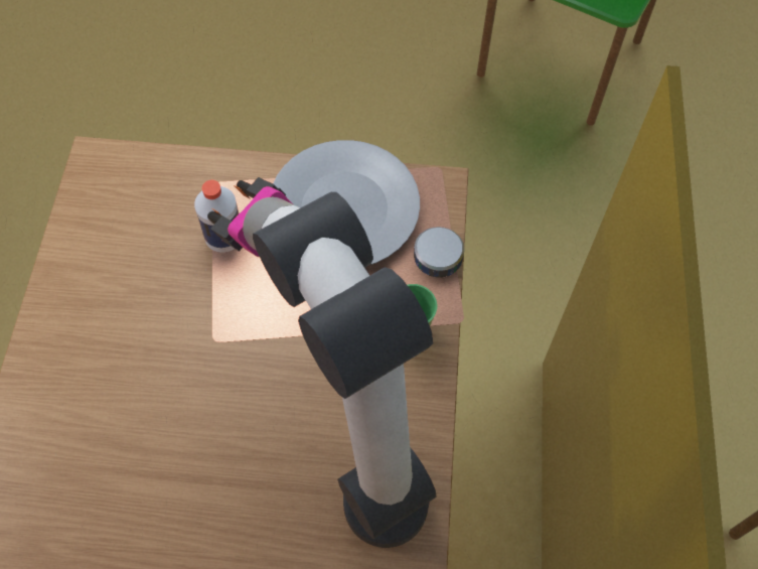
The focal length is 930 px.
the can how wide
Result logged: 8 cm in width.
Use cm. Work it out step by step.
Actual span ≈ 8.0 cm (your figure)
So the width is 8.0 cm.
